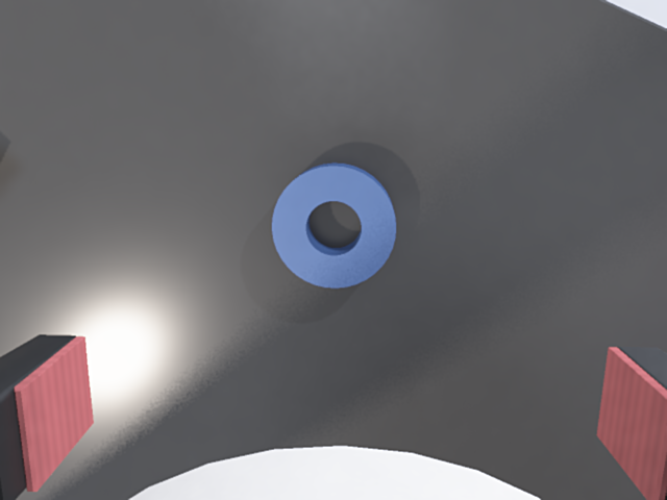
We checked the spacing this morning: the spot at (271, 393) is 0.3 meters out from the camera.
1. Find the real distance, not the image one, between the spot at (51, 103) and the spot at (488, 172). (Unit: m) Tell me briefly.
Straight line: 0.209 meters.
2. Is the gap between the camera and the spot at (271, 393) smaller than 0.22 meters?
no
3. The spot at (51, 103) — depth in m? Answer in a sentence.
That's 0.271 meters.
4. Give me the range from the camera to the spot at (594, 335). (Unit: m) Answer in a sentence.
The camera is 0.282 meters from the spot at (594, 335).
